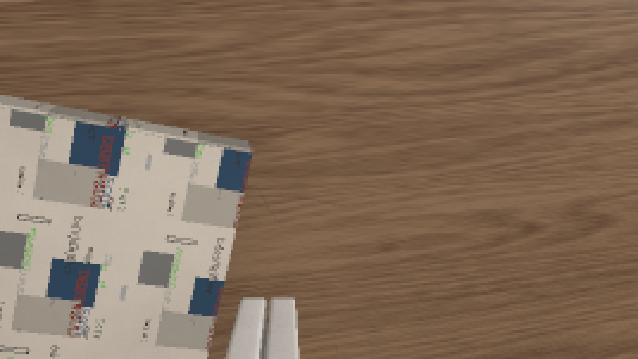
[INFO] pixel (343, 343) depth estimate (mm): 266
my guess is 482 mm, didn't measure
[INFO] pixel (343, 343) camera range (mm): 266
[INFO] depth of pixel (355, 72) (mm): 230
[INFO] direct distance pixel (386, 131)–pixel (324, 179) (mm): 32
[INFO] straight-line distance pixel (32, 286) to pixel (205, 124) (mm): 84
